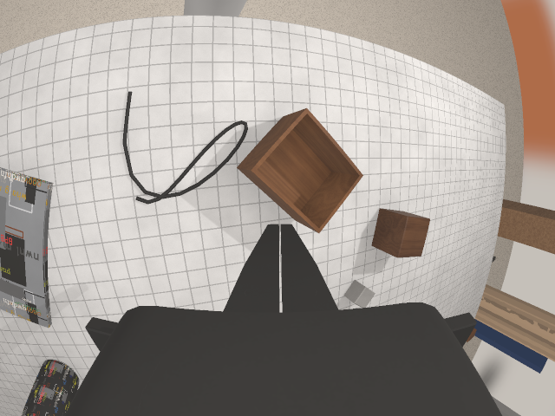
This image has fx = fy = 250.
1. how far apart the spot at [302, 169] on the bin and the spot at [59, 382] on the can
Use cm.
44.6 cm.
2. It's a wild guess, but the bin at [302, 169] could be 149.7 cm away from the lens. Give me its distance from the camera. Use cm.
30.7 cm.
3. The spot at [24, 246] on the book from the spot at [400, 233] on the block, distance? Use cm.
48.5 cm.
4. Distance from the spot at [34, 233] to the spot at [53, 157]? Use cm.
8.9 cm.
